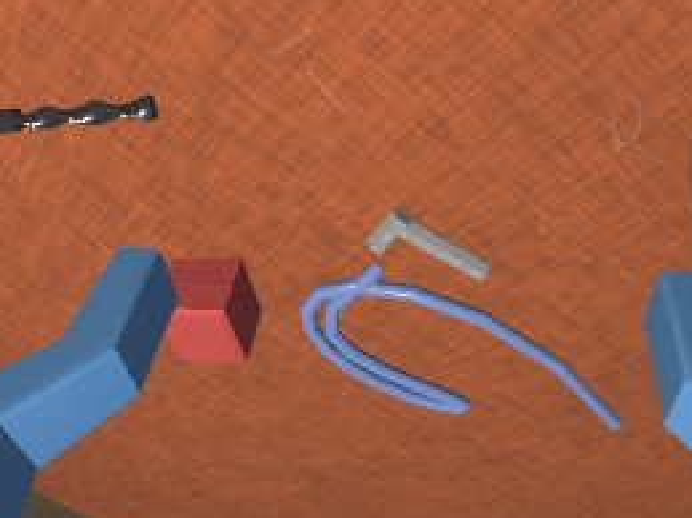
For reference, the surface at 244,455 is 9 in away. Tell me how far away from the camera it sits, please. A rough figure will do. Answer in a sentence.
The answer is 9 in.
